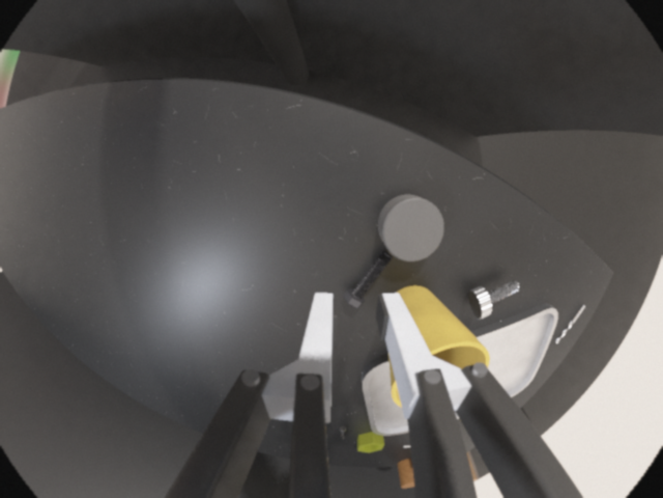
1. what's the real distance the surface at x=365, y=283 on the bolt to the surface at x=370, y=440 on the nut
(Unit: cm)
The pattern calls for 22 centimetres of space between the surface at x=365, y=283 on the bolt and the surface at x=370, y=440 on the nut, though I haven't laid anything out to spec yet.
27.5 centimetres
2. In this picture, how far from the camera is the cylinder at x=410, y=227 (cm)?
15.9 centimetres
